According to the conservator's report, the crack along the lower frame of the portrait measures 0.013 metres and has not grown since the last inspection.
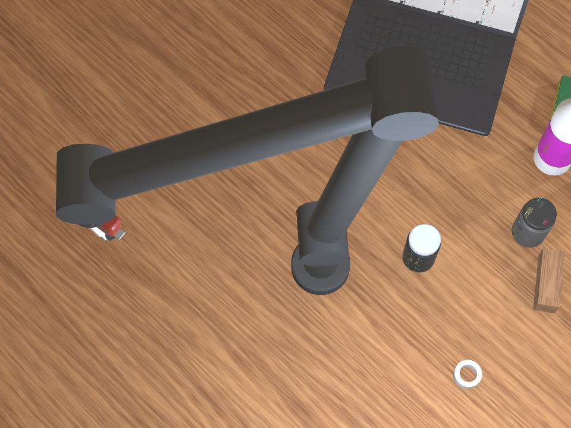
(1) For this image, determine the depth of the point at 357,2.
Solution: 2.19 metres
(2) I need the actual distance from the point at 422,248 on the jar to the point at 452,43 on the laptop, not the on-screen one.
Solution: 0.5 metres
